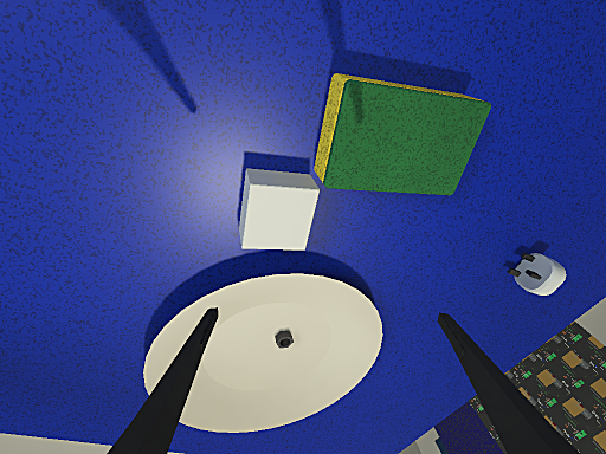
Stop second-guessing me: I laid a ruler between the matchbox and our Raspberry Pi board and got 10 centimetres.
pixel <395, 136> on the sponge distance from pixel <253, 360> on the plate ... 27 centimetres
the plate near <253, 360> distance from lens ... 35 centimetres
